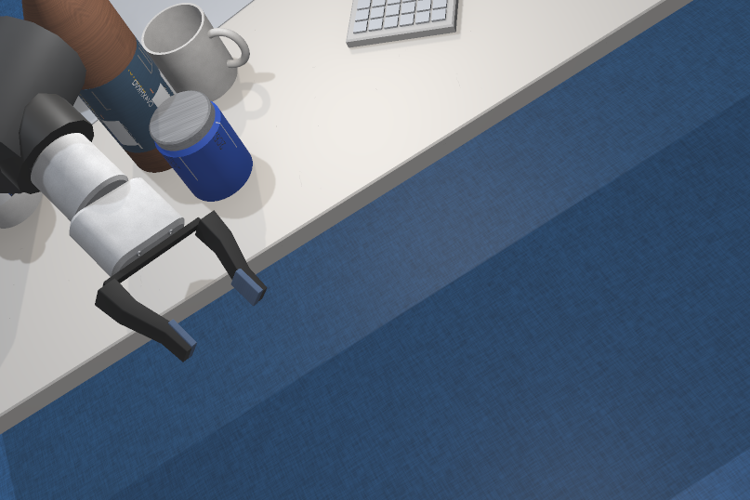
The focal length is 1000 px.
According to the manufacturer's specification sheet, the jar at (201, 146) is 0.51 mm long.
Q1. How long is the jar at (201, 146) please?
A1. Roughly 125 mm. The 0.51 mm figure must have the wrong number or unit.

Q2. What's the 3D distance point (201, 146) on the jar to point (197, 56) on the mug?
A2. ~161 mm

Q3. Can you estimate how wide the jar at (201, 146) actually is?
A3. ~74 mm

